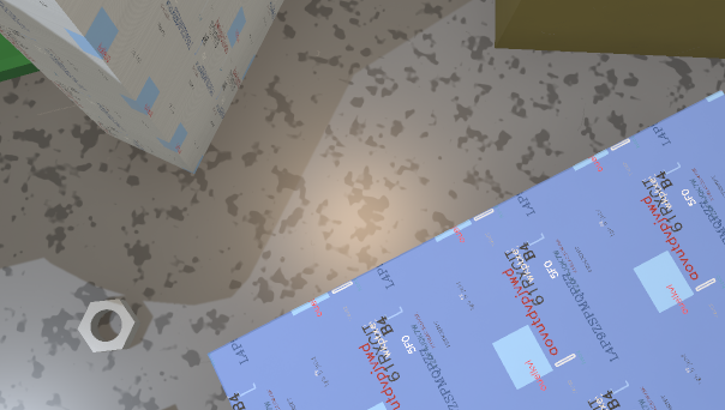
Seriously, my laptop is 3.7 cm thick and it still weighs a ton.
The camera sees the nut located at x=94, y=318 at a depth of 40.9 cm.
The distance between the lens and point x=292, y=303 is 42.5 cm.
